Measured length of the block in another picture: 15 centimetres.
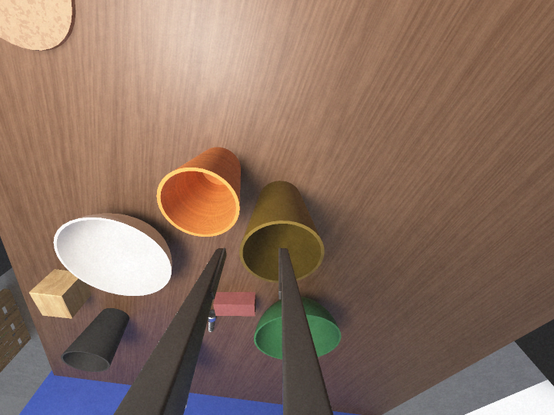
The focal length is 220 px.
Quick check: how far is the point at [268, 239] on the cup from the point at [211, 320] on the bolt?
about 24.4 centimetres

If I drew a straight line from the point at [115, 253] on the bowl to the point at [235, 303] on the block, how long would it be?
about 19.6 centimetres

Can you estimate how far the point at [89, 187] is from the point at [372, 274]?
about 42.4 centimetres

